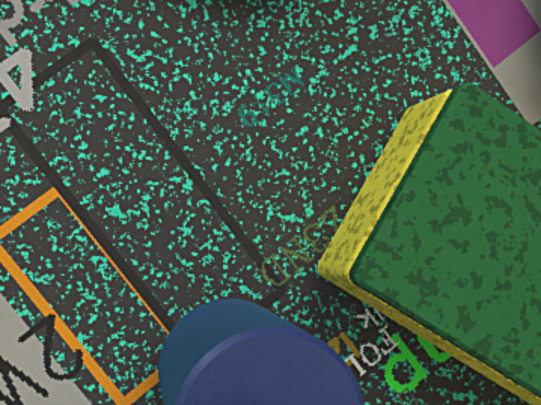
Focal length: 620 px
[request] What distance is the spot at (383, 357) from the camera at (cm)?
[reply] 17.8
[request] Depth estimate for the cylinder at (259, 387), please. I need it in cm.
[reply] 11.6
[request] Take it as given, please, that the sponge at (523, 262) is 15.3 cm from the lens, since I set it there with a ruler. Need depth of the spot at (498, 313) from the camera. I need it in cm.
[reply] 15.1
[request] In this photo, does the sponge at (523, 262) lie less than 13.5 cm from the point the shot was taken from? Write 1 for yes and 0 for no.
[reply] 0
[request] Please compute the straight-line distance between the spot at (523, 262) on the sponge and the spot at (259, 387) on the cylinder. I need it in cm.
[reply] 7.6
